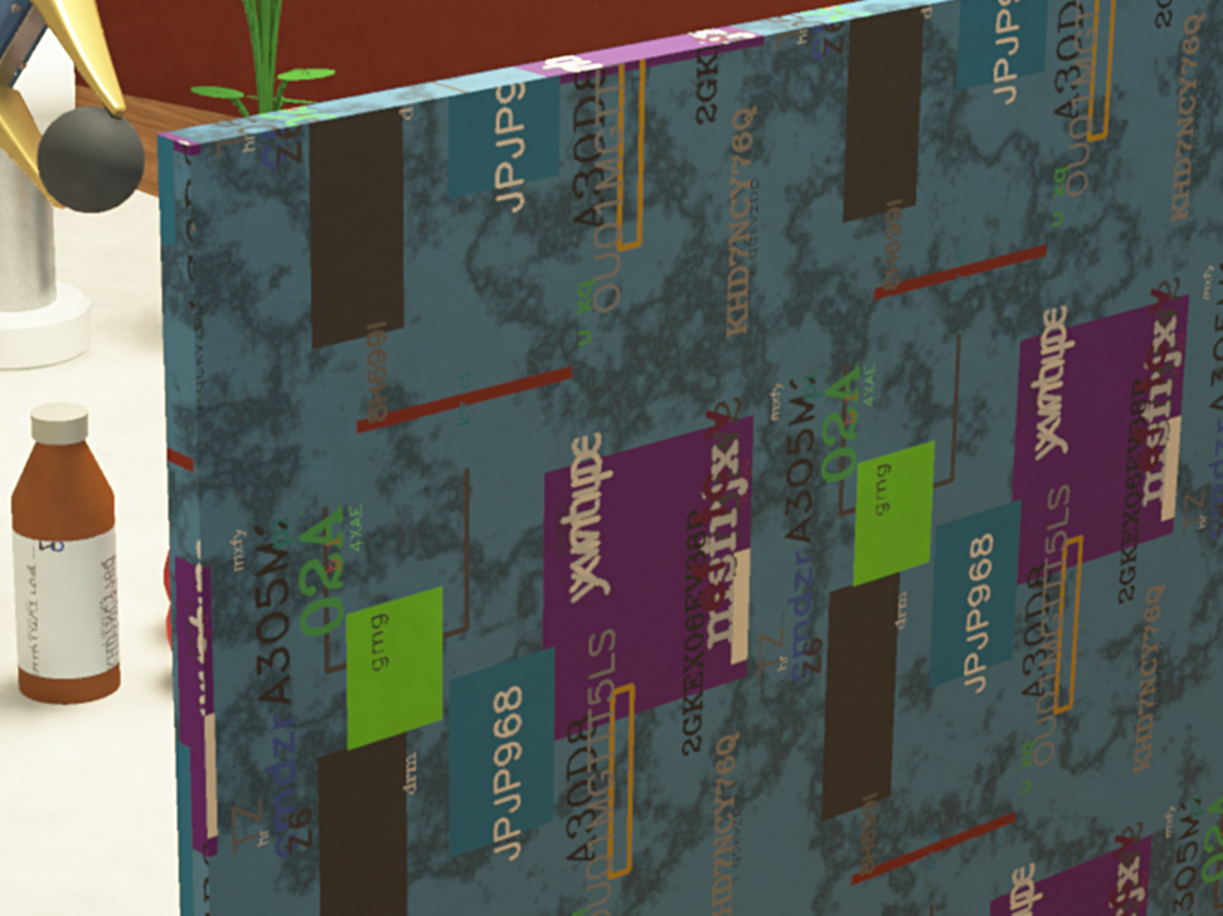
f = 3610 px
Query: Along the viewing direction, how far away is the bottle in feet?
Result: Approximately 6.1 ft.
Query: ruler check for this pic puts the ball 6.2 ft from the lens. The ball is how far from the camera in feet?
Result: Based on your figure, 6.2 ft.
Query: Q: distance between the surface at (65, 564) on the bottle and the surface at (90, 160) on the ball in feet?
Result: It comes to 0.7 ft.
